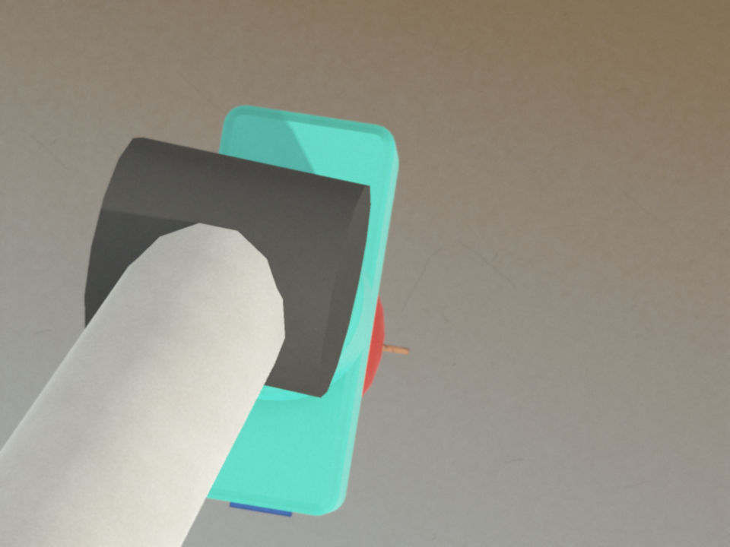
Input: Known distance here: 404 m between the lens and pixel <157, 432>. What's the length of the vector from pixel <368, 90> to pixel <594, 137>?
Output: Roughly 143 mm in a straight line.
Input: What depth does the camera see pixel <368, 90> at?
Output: Maybe 1253 mm.
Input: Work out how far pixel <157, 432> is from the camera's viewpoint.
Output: Roughly 404 mm. The 404 m figure must have the wrong number or unit.
